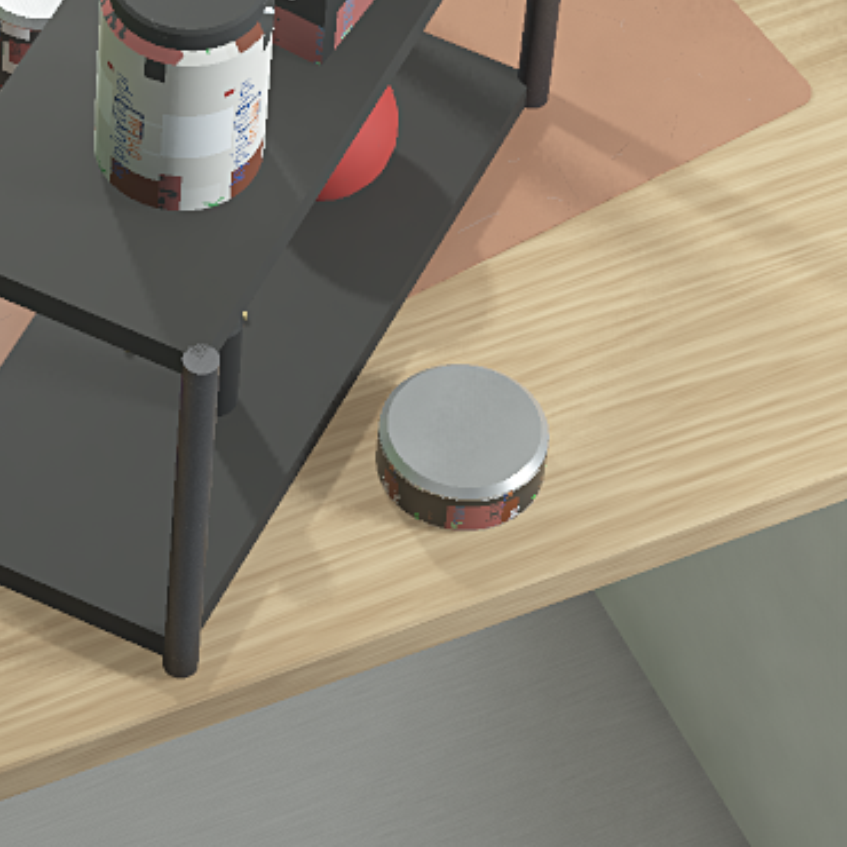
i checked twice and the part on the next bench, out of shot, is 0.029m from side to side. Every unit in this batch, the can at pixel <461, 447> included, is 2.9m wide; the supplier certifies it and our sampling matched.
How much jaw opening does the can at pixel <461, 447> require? Roughly 0.08m. The 2.9m figure must have the wrong number or unit.
